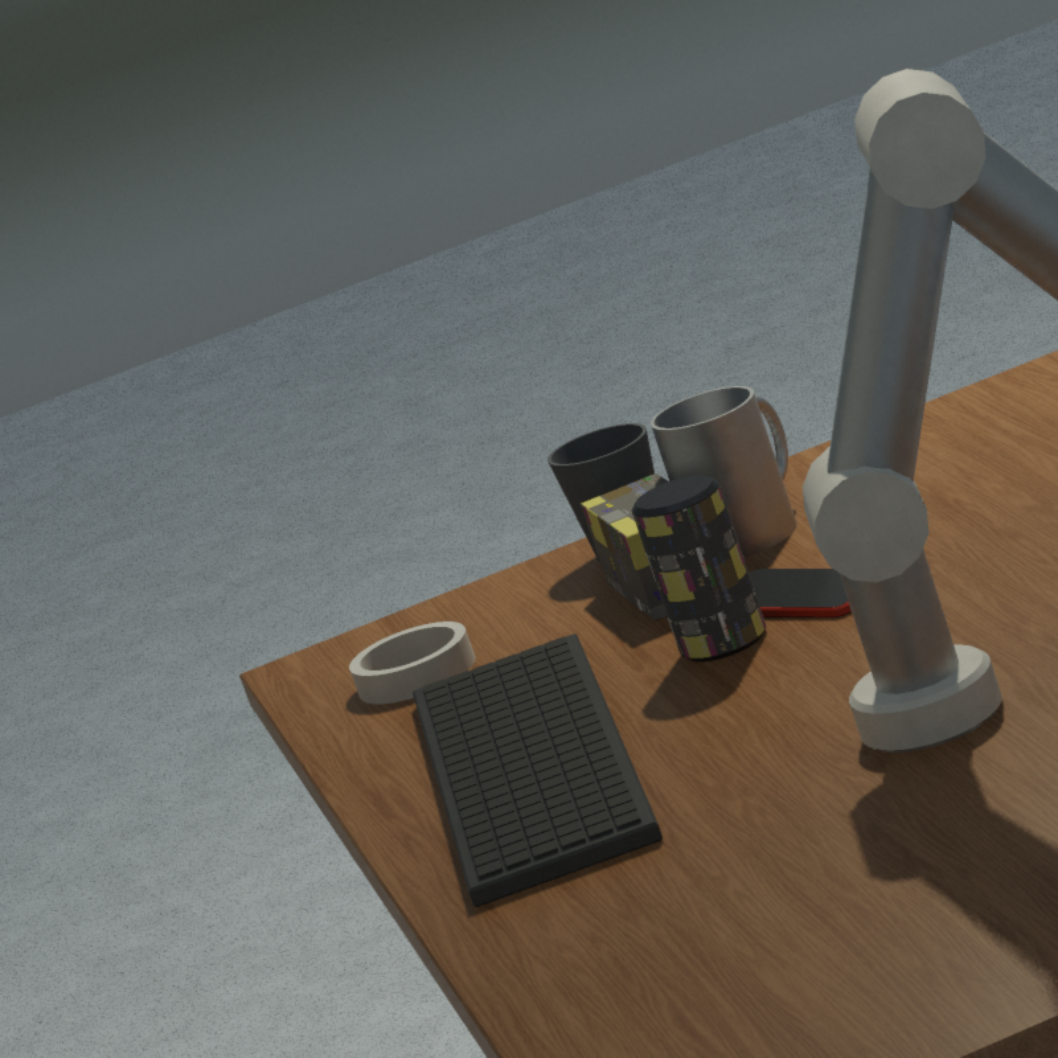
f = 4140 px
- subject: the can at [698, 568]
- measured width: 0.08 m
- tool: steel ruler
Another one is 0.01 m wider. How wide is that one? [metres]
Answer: 0.09
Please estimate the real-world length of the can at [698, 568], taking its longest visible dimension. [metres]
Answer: 0.17
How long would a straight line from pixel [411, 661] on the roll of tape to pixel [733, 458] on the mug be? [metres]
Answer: 0.37
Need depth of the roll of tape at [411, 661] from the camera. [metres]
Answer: 3.96
